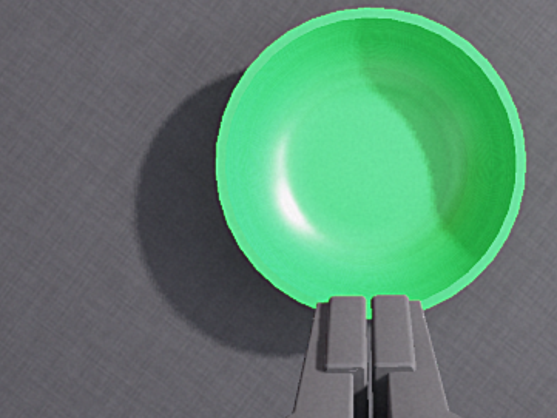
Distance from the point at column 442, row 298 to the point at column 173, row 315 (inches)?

My estimate is 3.8 inches.

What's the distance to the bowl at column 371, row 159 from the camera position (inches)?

Roughly 11.1 inches from the viewpoint.

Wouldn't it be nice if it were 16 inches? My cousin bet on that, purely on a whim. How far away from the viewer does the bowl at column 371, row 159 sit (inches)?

Estimated at 11.1 inches.

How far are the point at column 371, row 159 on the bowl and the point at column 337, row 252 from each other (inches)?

Estimated: 1.3 inches.

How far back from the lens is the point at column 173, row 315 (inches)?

It's roughly 11.5 inches from the lens.

